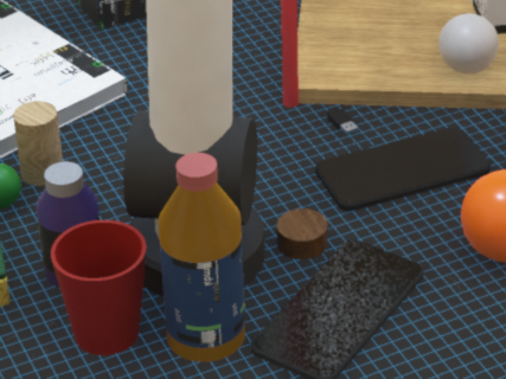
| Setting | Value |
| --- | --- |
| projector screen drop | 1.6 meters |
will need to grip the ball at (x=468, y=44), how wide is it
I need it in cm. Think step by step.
Depth ≈ 160.0 cm
Opposite edges: (439, 44), (498, 44)
Apparent size = 498 − 439 = 59 px
Focal length ≈ 1690 px
Real size = depth × apparent size / focal length = 160.0 × 59 / 1690 = 5.6 cm
